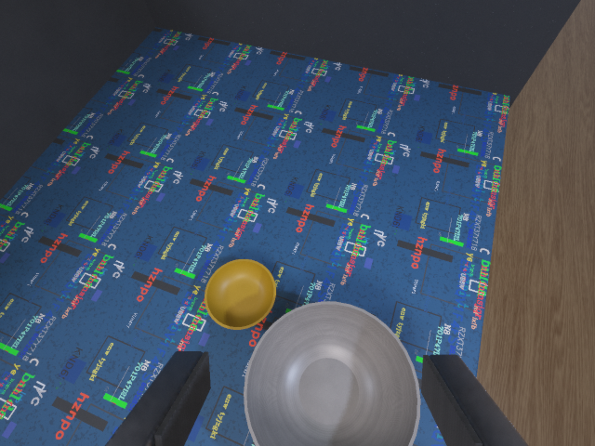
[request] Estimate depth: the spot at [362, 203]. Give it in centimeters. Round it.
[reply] 50 cm.
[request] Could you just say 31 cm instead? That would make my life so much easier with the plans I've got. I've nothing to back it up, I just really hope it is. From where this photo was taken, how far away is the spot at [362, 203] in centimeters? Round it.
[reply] 50 cm.
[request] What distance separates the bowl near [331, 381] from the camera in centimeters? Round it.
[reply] 39 cm.
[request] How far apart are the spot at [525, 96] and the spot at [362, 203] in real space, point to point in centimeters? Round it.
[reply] 159 cm.
